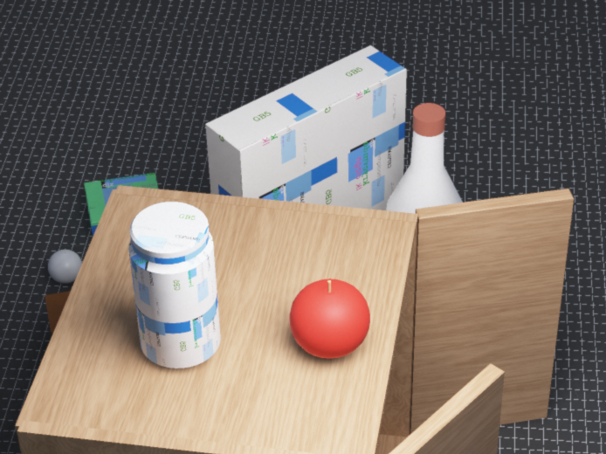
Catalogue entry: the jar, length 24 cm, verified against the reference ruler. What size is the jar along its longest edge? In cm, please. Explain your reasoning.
Real size ≈ 24.0 cm (given)
There's nothing to calculate: the length is 24.0 cm.
